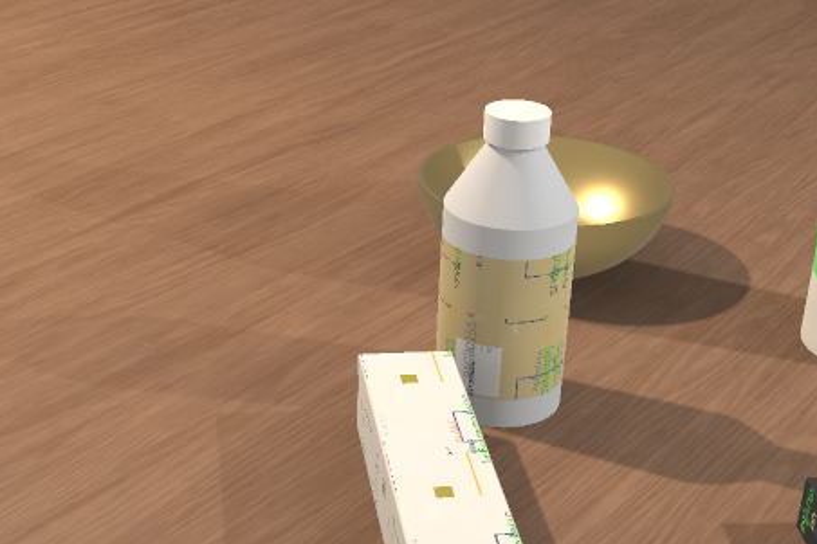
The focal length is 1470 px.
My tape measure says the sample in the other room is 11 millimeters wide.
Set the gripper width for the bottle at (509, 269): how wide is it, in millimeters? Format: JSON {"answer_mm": 61}
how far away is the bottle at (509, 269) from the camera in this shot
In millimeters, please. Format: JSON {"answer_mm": 665}
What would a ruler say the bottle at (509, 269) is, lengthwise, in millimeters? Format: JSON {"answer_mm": 153}
